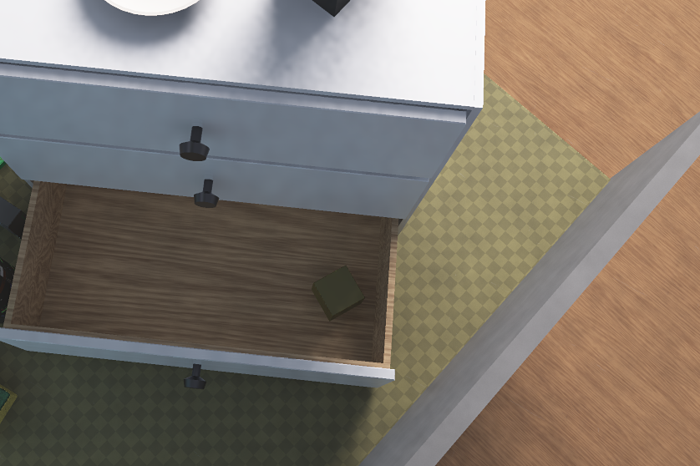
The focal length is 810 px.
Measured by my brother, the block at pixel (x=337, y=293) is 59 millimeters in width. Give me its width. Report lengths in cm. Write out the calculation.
Physical size ~ 5.9 cm (your figure)
There's nothing to calculate: the width is 5.9 cm.
